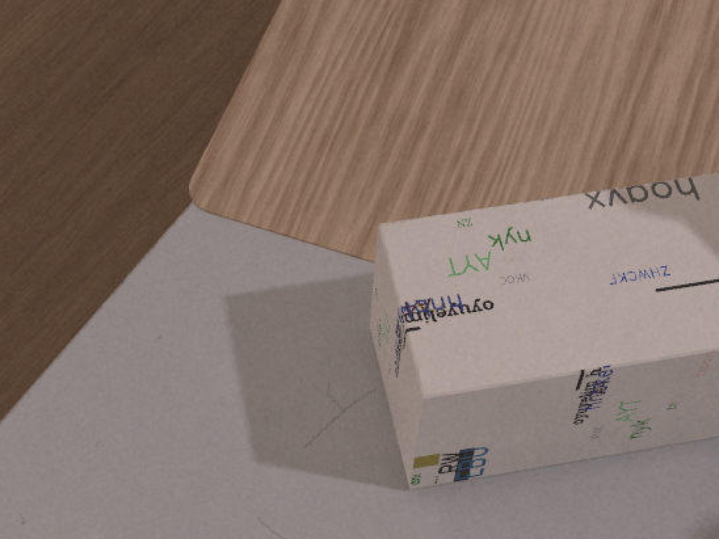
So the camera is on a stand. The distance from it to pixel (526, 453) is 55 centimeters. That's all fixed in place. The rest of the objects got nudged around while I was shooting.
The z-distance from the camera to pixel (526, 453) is 55 centimeters.
